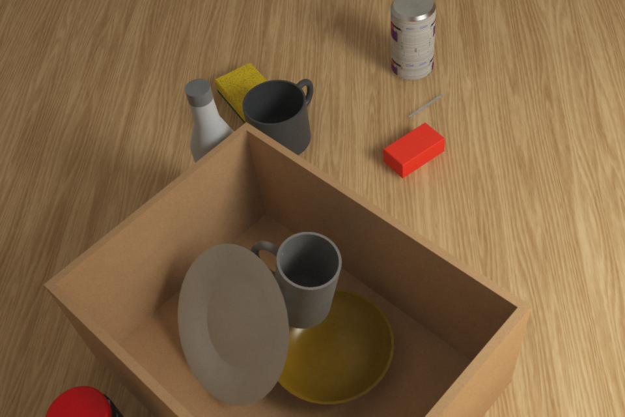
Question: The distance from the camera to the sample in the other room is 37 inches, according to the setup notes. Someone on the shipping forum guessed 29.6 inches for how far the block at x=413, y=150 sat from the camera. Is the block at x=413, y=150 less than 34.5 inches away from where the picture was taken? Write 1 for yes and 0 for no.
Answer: 0

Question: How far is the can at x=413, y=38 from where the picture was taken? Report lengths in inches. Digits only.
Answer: 43.2

